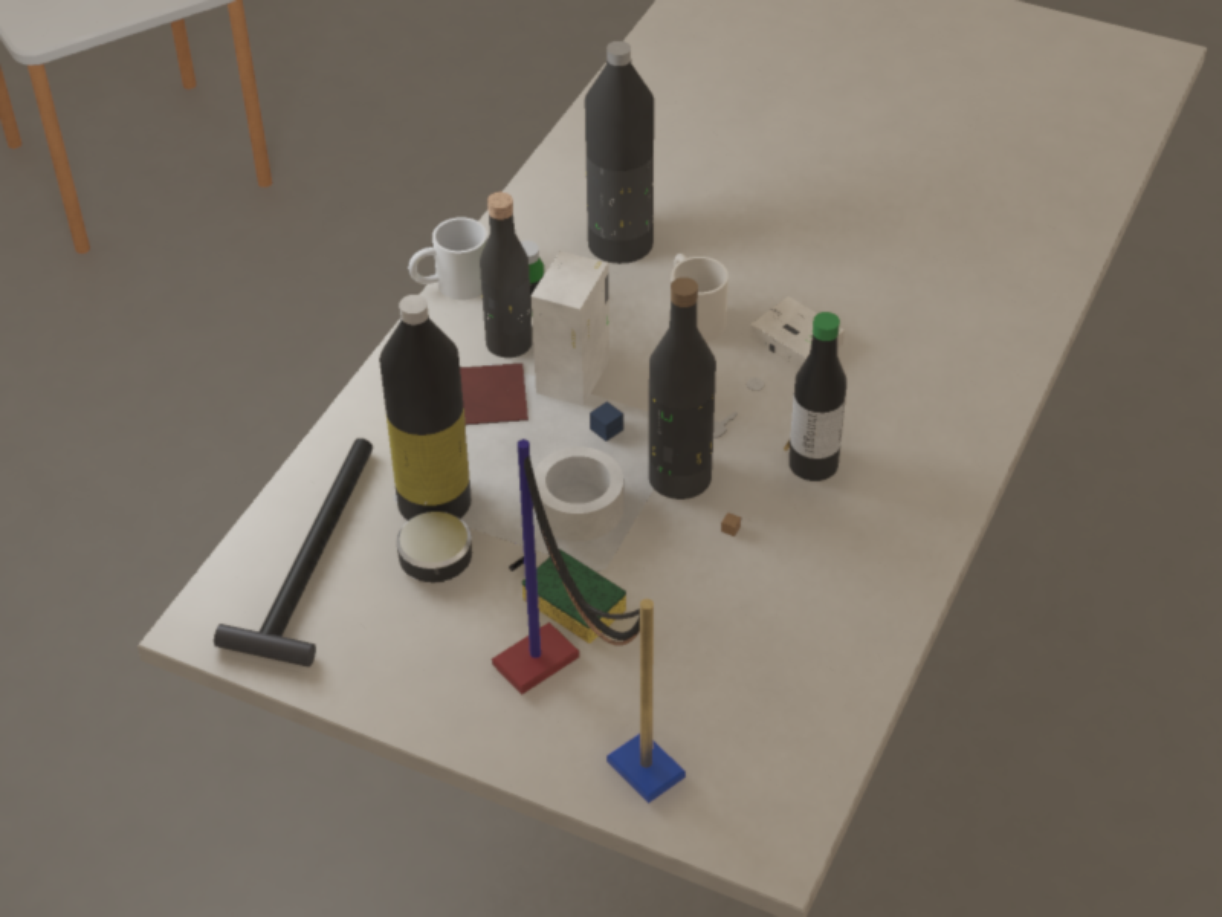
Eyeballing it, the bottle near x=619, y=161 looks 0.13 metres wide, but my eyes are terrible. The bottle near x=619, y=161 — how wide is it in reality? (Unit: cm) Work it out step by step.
Distance ~ 258.8 cm
Edge pixels: (585, 152), (653, 152)
Size in the image = 653 - 585 = 68 px
Focal length ~ 2040 px
Real size = distance * size in the image / focal length = 258.8 * 68 / 2040 = 8.6 cm
